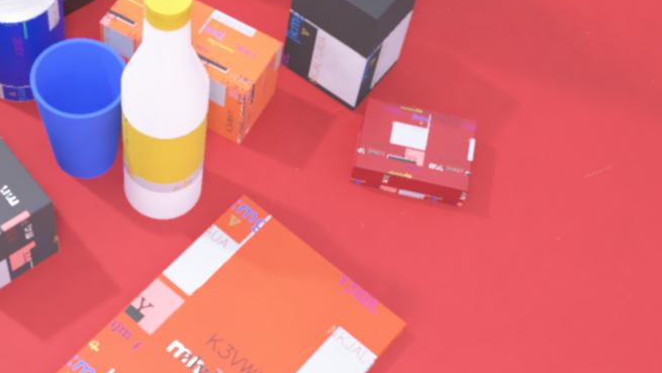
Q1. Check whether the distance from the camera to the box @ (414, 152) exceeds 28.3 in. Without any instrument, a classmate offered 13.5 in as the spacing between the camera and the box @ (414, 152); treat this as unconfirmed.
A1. yes

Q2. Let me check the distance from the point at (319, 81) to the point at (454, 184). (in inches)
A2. roughly 5.7 in

